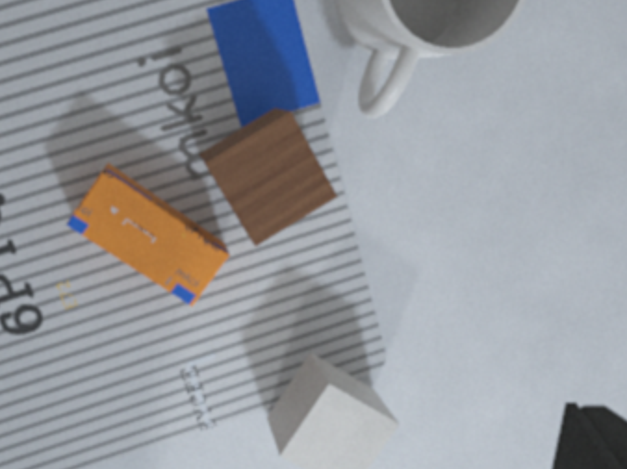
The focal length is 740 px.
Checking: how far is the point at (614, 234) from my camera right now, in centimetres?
Its depth is about 50.1 cm.
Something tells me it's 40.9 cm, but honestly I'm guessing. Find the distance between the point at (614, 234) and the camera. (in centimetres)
The point at (614, 234) sits about 50.1 cm away.
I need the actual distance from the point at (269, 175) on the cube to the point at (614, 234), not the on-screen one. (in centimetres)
Roughly 24.9 cm.
